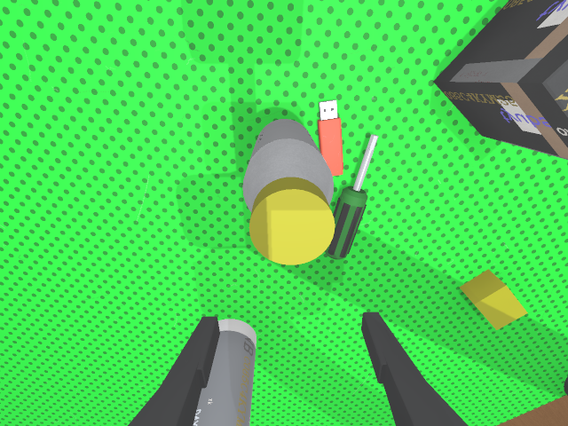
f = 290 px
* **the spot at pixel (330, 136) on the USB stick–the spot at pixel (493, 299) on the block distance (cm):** 20.7
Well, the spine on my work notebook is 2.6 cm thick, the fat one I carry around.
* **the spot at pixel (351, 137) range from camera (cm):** 21.6
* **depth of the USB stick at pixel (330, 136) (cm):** 20.6
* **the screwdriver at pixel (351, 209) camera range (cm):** 21.8
